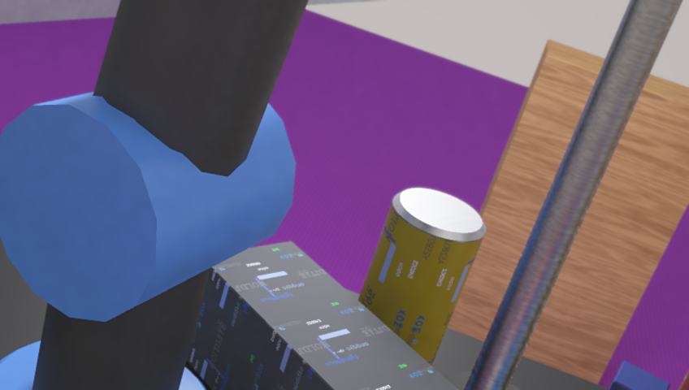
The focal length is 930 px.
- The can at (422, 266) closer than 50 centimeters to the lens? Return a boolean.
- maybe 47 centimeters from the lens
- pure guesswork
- false
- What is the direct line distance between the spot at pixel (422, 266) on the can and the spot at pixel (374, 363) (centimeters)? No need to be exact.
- 10 centimeters
